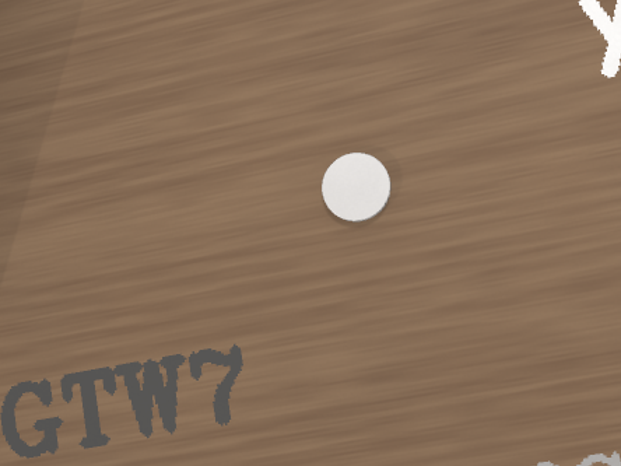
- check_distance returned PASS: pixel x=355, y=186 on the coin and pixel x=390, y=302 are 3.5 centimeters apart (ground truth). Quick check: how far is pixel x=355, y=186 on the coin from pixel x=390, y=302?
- 3.5 centimeters
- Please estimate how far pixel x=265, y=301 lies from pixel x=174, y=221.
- 3.7 centimeters
